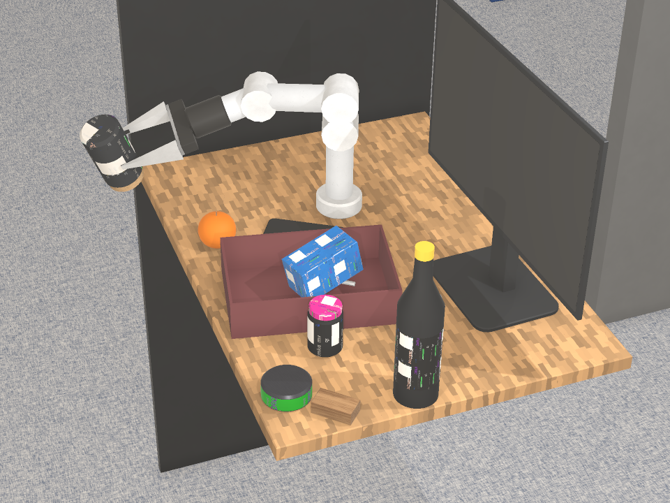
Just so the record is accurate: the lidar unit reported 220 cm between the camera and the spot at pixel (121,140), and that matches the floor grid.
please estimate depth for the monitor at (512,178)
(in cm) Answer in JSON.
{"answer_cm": 197}

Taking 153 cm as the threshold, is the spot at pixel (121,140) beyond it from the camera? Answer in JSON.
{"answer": true}

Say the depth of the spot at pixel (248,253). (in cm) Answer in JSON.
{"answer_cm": 214}

